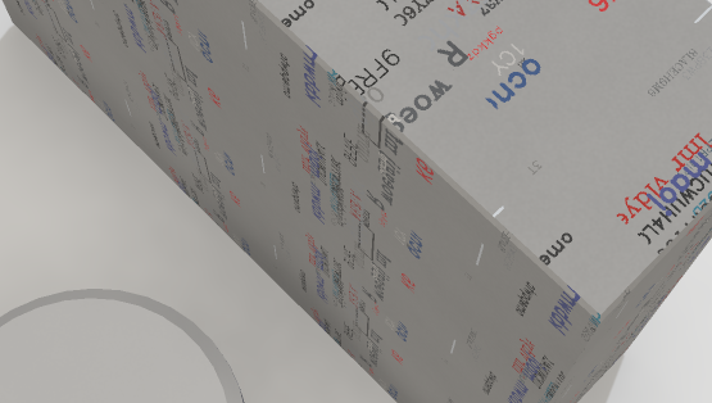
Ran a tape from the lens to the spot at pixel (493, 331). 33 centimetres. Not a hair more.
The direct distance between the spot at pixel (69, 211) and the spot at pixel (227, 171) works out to 11 centimetres.
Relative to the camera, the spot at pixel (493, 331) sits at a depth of 33 centimetres.
